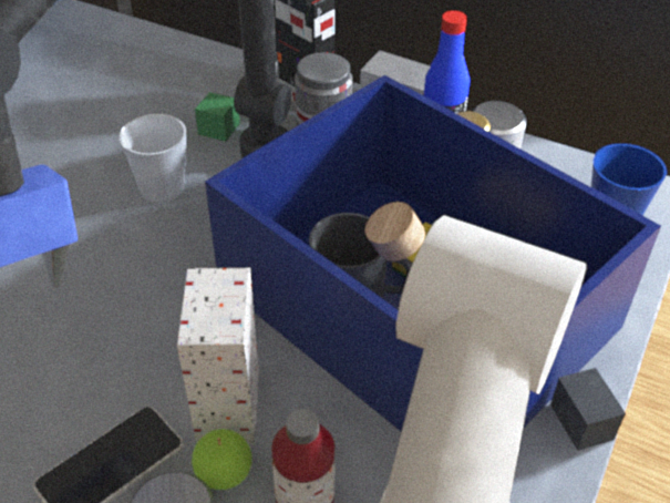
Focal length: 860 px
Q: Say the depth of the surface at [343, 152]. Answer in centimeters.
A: 112.1
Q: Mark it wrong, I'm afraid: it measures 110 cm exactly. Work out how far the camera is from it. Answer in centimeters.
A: 110
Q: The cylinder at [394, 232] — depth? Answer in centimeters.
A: 93.3
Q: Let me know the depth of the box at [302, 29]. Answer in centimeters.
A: 122.5
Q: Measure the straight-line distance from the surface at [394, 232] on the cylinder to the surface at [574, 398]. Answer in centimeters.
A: 25.5
